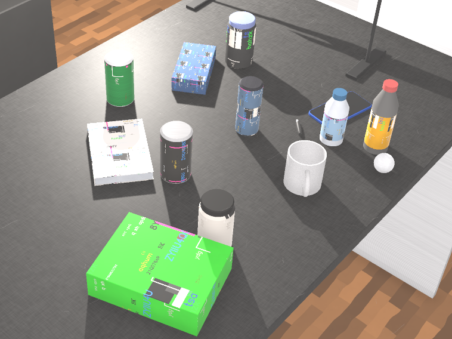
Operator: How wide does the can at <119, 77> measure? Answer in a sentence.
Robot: In reality, the can at <119, 77> is 0.2 feet wide.
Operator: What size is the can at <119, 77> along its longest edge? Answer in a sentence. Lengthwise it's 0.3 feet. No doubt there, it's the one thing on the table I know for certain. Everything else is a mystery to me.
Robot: The overall length of the can at <119, 77> works out to 0.3 feet.
